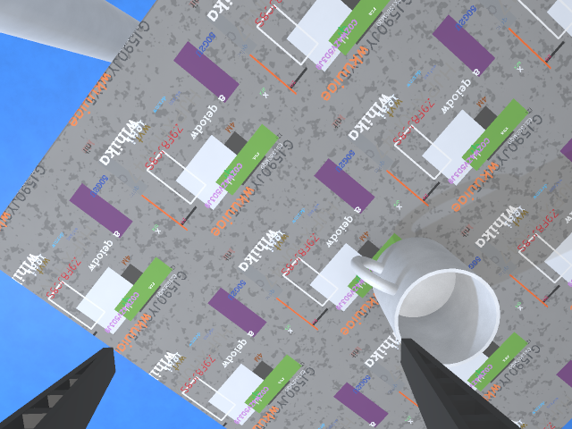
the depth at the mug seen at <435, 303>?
The camera is 508 mm from the mug seen at <435, 303>.
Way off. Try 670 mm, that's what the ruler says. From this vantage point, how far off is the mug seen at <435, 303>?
The camera is 670 mm from the mug seen at <435, 303>.
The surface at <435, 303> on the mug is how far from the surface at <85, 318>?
I get 471 mm.
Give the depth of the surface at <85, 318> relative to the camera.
672 mm from the camera.
